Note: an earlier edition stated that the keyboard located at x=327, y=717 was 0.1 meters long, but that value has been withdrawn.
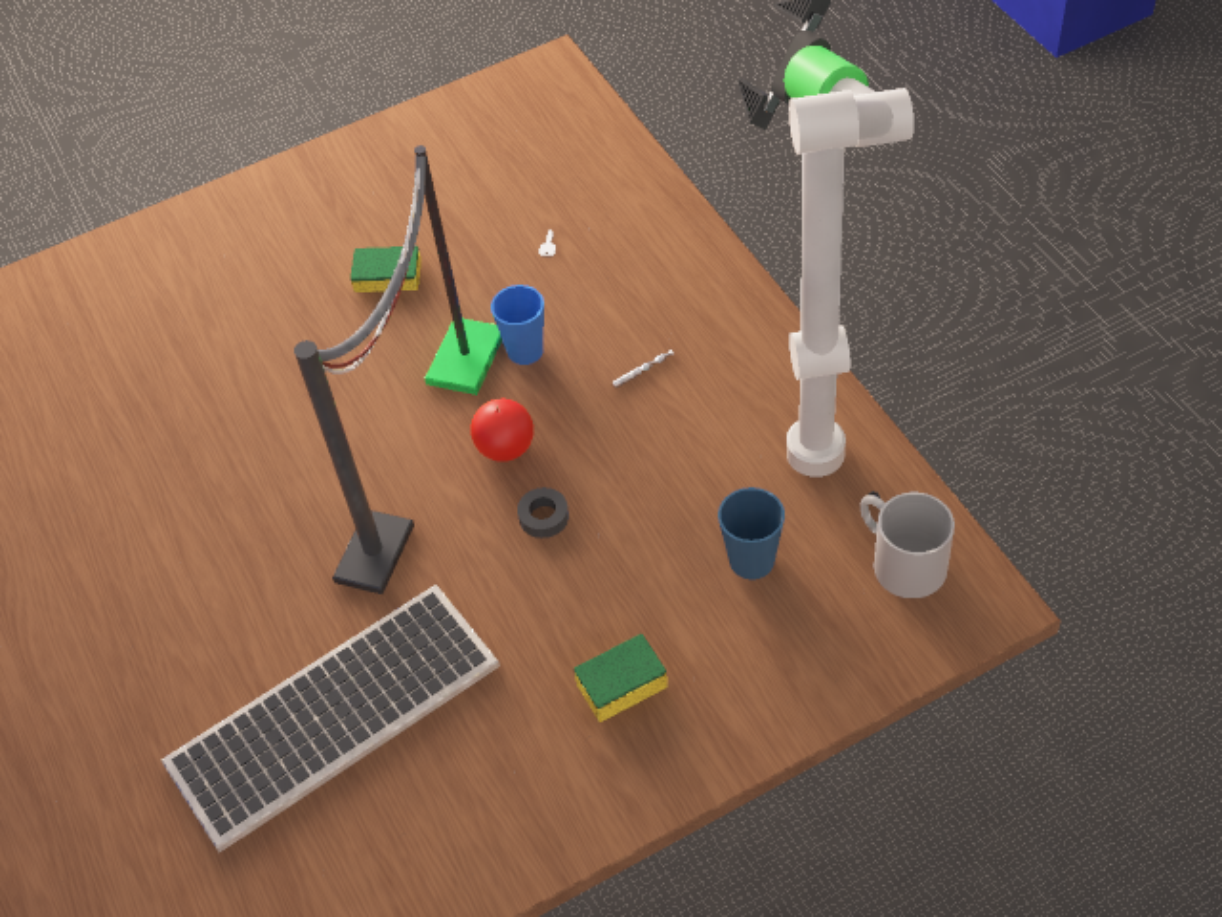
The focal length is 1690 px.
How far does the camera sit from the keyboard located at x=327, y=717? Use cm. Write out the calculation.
True size: about 35.4 cm
Edges: (190, 805), (466, 623)
Apparent size = sqrt((466 - 190)^2 + (805 - 623)^2) = 331 px
Depth = focal length * true size / apparent size = 1690 * 35.4 / 331 = 180.7 cm
